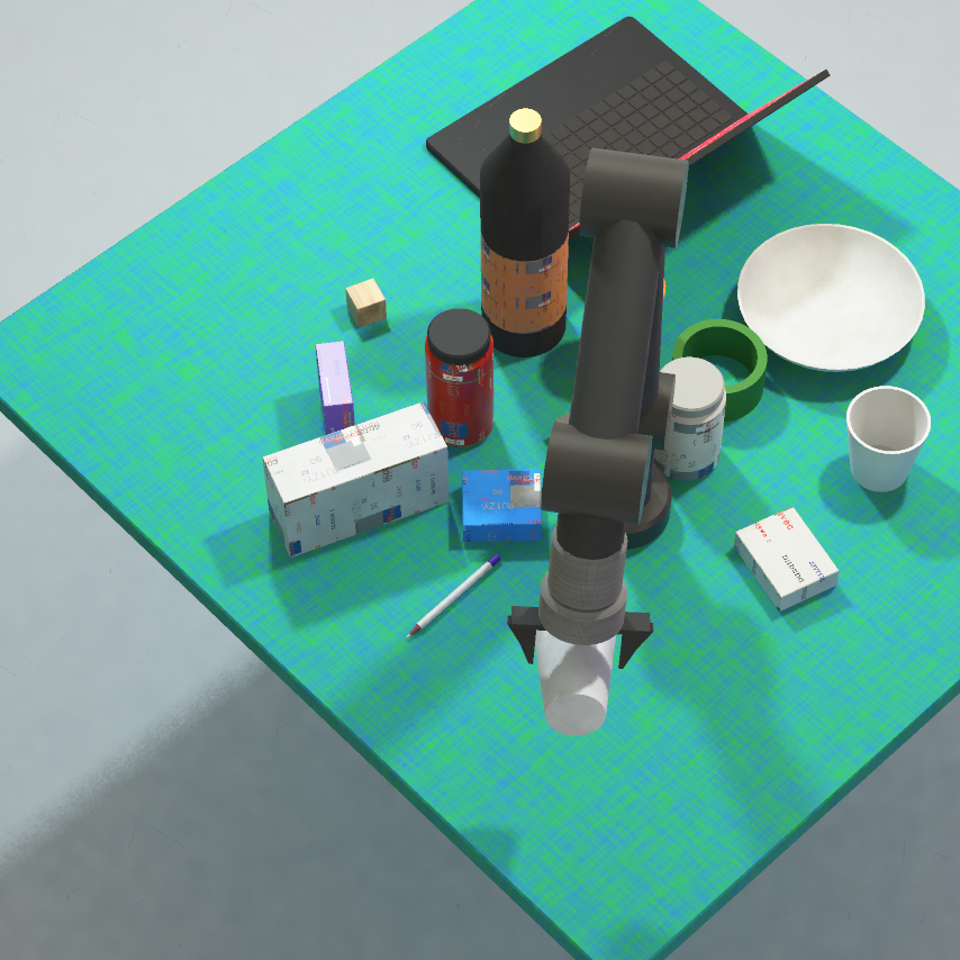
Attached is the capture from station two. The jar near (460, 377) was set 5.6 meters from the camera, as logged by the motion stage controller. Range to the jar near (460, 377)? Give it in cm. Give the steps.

Depth = 560.0 cm (from the question)
So the depth is 560.0 cm.
